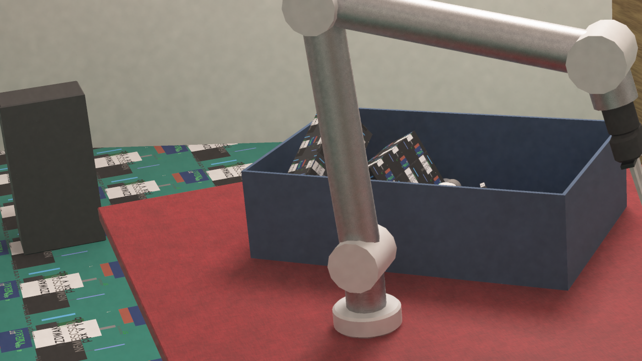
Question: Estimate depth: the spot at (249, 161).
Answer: 5.49 m.

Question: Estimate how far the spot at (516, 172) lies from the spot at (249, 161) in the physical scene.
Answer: 2.75 m.

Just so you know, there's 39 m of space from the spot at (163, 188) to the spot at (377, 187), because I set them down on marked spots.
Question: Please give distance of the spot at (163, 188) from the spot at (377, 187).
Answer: About 2.86 m, going by the photo. Is 39 m a typo?

